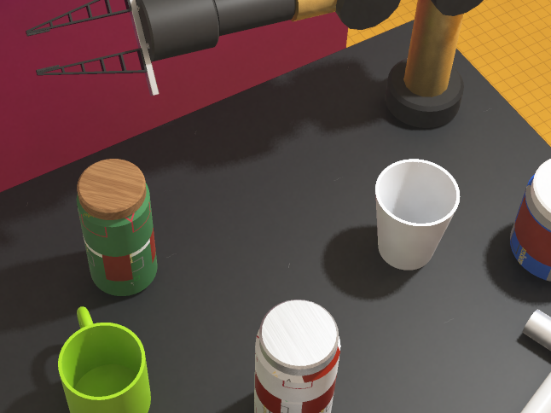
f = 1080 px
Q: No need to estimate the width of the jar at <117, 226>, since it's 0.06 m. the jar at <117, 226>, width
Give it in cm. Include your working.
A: Actual size = 6.0 cm (as stated)
There's nothing to calculate: the width is 6.0 cm.
